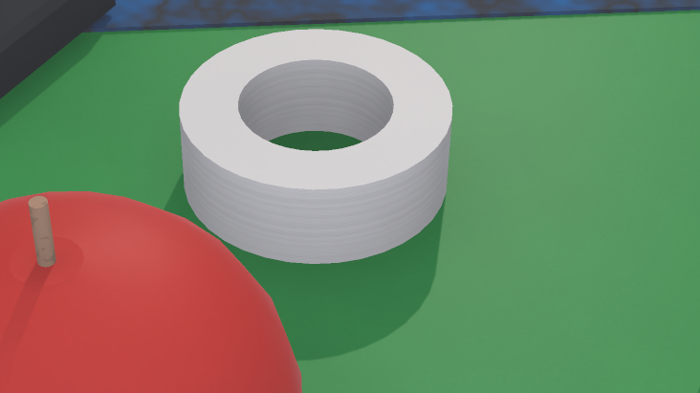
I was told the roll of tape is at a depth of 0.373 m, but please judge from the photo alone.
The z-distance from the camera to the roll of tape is 0.275 m.
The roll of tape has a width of 0.053 m.
